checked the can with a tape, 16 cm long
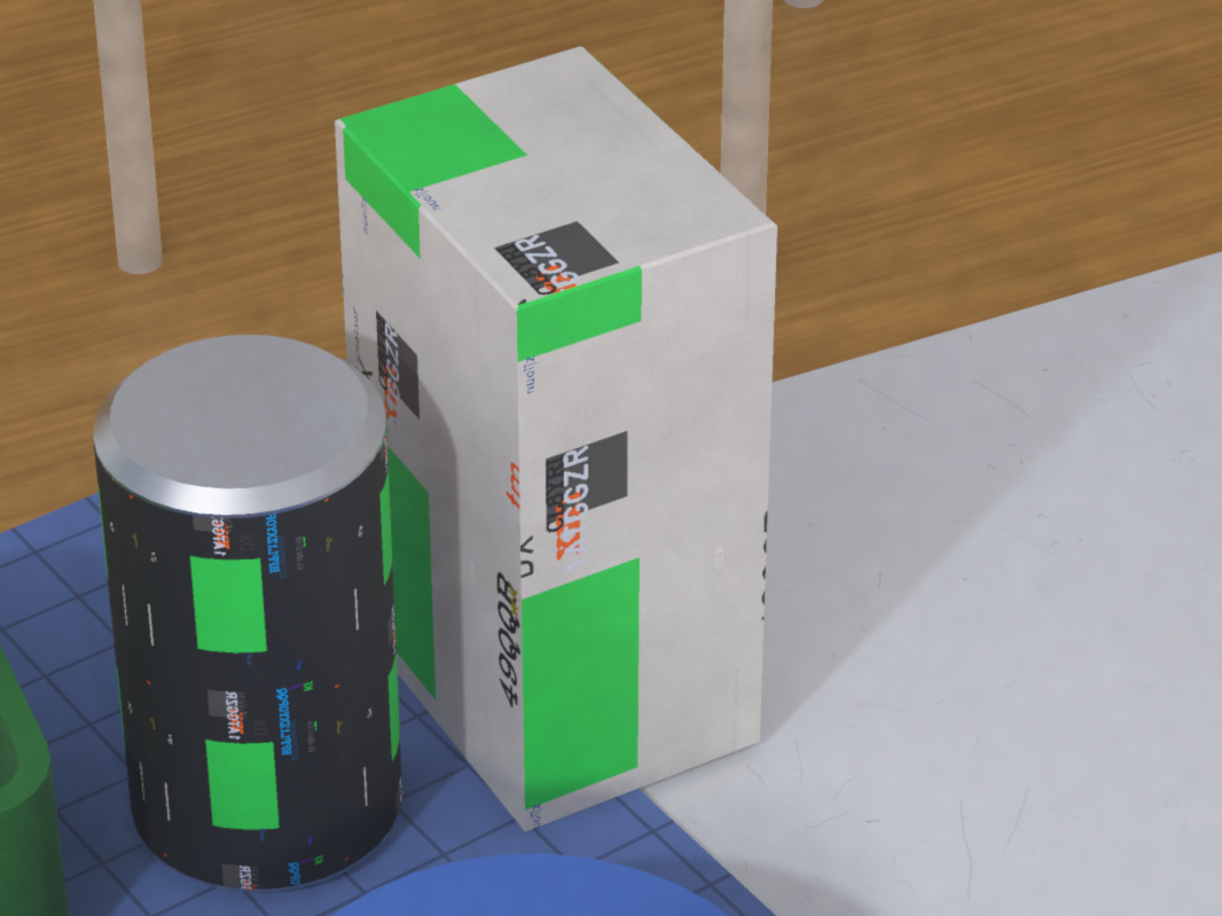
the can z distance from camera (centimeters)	102
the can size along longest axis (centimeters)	16
